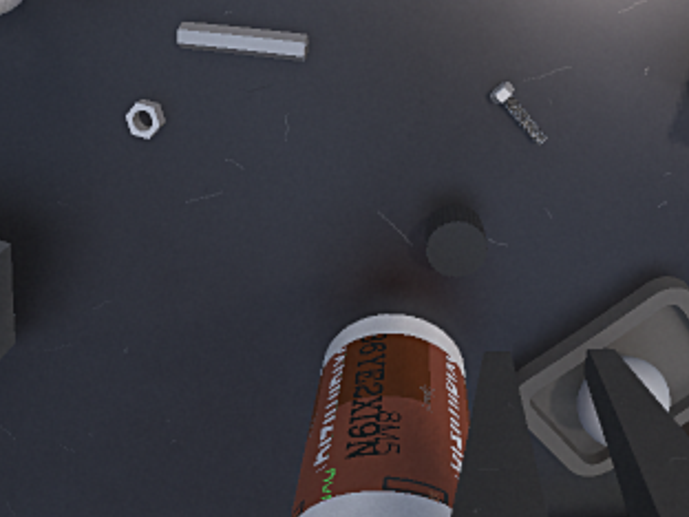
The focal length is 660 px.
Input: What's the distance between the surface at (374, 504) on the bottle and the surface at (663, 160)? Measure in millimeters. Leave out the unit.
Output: 169
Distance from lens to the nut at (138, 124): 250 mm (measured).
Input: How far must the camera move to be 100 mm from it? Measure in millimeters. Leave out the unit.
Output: 150
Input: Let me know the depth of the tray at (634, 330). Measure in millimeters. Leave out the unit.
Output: 268
